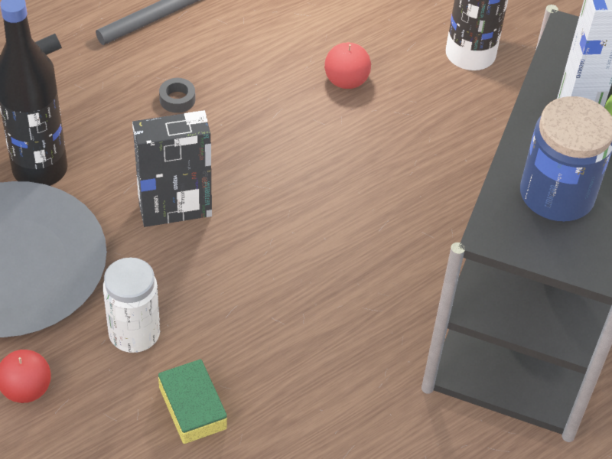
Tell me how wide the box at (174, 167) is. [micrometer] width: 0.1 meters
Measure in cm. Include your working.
Actual size ≈ 10.0 cm (given)
There's nothing to calculate: the width is 10.0 cm.
